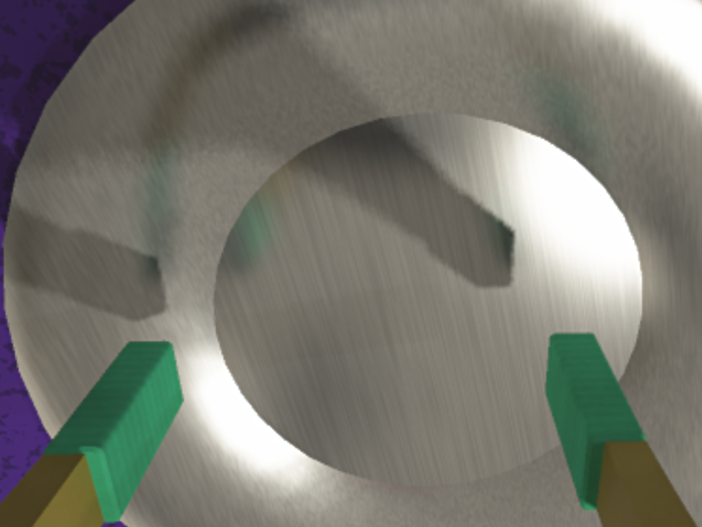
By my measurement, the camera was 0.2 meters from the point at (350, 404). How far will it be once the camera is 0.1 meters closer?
0.1 meters.

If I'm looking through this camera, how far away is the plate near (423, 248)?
Approximately 0.173 meters.

